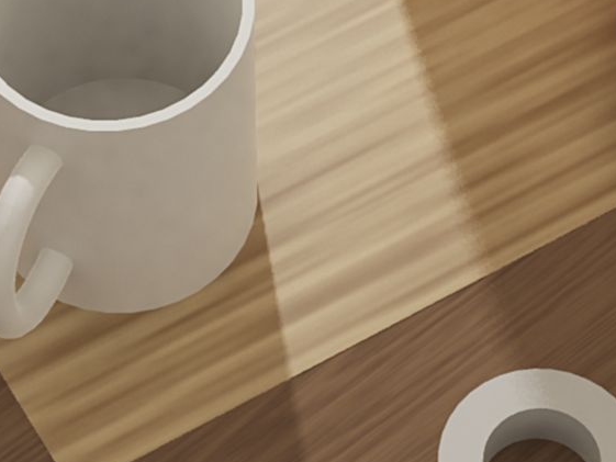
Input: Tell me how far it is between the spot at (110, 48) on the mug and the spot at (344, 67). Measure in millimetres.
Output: 70 millimeters
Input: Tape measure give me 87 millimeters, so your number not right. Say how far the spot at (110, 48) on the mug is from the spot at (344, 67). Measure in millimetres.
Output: 87 millimeters
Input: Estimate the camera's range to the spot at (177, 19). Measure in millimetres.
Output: 1396 millimeters
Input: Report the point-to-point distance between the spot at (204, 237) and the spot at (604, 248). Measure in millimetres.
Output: 144 millimeters
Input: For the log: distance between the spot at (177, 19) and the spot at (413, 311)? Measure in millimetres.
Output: 130 millimeters
